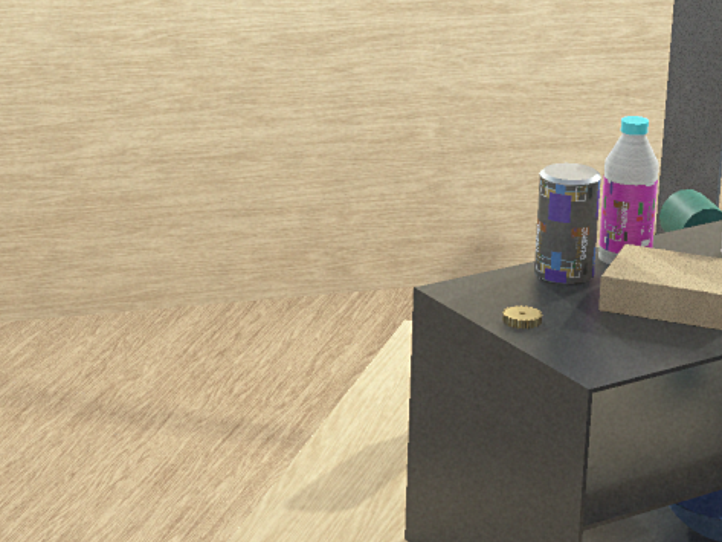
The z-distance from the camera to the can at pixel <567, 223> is 2.3m.
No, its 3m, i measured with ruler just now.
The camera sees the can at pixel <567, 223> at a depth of 3m.
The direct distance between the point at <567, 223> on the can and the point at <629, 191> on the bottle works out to 0.13m.
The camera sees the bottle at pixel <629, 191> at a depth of 3.07m.
